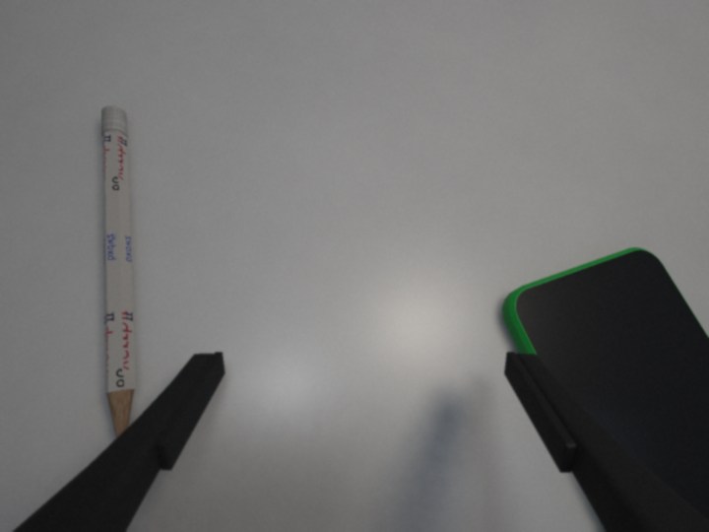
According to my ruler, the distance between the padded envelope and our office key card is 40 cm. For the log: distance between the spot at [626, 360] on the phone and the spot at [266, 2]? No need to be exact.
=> 22 cm
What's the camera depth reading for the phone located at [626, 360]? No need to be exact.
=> 16 cm
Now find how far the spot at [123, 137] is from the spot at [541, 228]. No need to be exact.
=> 17 cm
